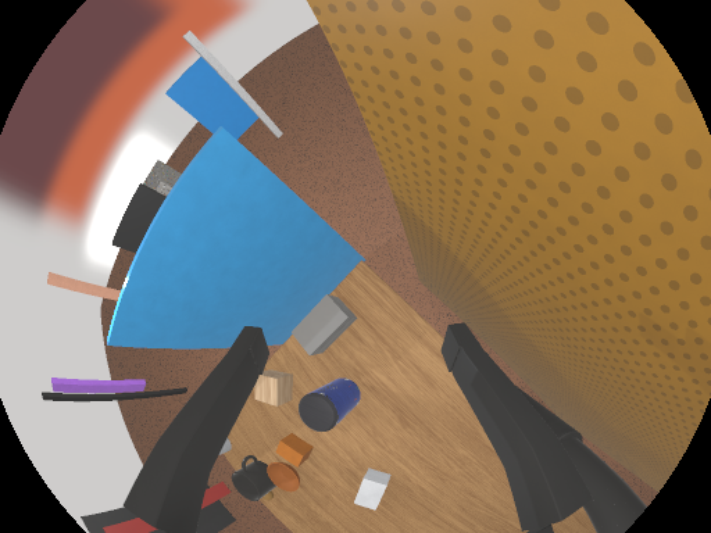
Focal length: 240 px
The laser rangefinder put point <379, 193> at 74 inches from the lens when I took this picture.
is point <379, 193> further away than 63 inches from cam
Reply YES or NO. YES
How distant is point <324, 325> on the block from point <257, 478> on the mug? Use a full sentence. Between point <257, 478> on the mug and point <324, 325> on the block, the distance is 22.6 inches.
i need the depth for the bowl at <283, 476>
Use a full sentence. Seen from the camera, the bowl at <283, 476> lies at a depth of 20.6 inches.
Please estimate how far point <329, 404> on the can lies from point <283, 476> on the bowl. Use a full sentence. In the real scene, point <329, 404> on the can and point <283, 476> on the bowl are separated by 18.6 inches, point to point.
